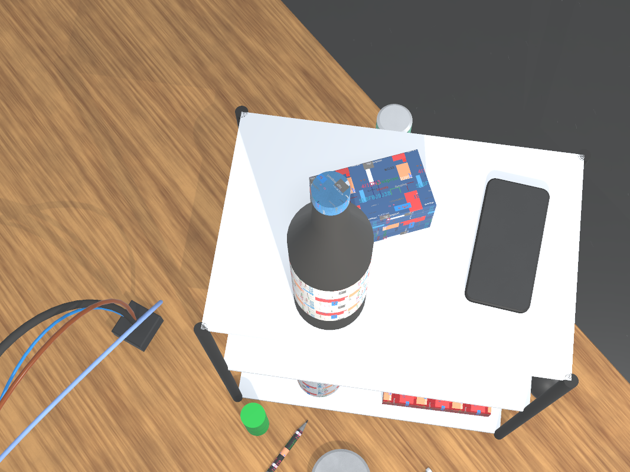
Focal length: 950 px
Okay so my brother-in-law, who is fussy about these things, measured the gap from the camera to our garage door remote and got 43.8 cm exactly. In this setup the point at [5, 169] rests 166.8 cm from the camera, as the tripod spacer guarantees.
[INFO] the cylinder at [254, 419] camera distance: 142.5 cm
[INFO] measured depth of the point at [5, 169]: 166.8 cm
